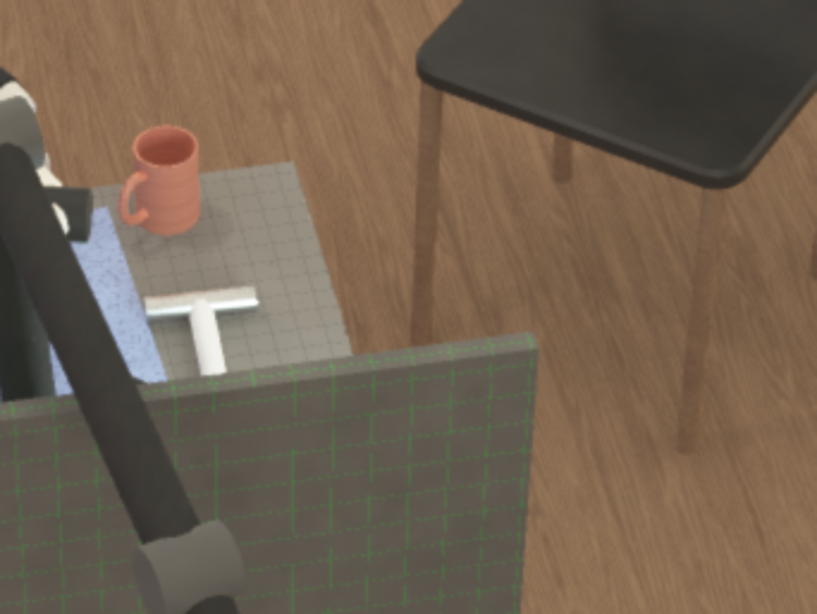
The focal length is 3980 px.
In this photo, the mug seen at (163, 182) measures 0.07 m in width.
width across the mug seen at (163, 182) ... 0.07 m
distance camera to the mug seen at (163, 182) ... 3.92 m
